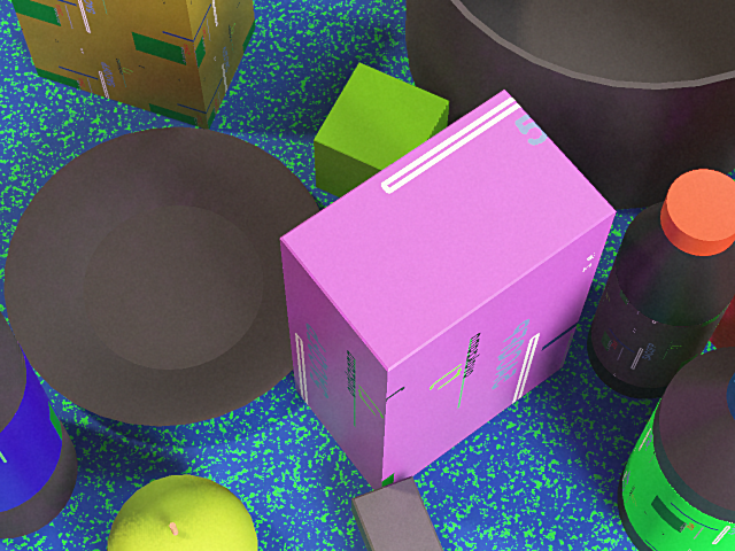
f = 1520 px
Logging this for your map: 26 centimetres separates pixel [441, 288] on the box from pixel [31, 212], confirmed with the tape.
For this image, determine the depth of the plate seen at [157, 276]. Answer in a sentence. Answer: The camera is 74.5 centimetres from the plate seen at [157, 276].
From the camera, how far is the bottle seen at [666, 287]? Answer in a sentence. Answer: That's 62.2 centimetres.
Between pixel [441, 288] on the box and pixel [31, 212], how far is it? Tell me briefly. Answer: 26 centimetres
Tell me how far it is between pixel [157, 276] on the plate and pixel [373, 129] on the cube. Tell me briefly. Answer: Straight line: 12.8 centimetres.
